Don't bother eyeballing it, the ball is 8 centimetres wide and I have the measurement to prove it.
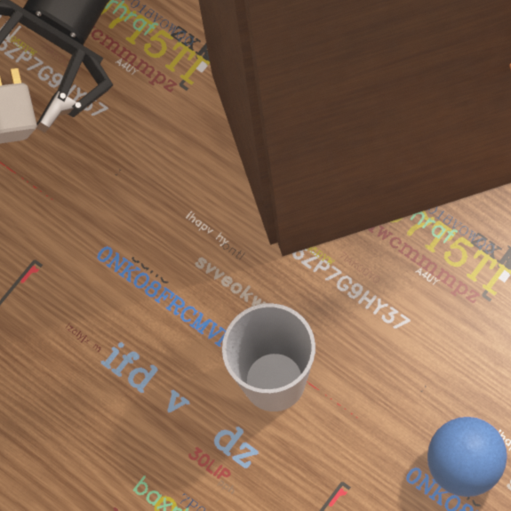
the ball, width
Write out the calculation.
Real size ≈ 8.0 cm, as given
No estimate is needed, so the answer is 8.0 cm.
